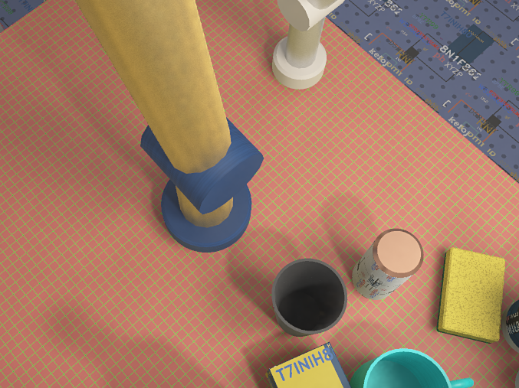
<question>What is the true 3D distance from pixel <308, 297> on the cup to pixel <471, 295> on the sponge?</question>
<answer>around 7.5 inches</answer>
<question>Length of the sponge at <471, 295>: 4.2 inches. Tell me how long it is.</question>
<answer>4.2 inches</answer>
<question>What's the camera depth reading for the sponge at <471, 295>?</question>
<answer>around 32.4 inches</answer>
